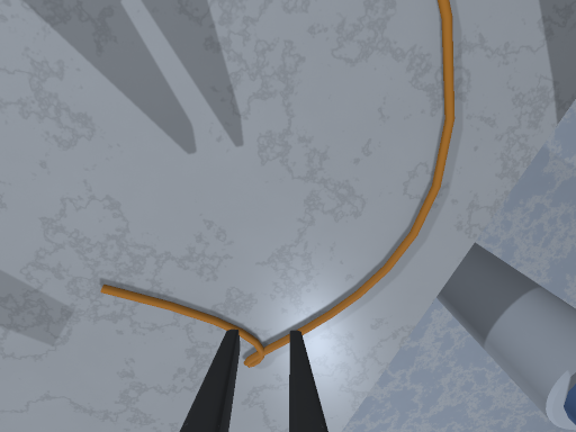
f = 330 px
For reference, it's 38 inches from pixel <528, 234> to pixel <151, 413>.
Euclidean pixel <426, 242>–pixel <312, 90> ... 4 inches
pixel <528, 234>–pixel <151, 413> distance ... 38 inches
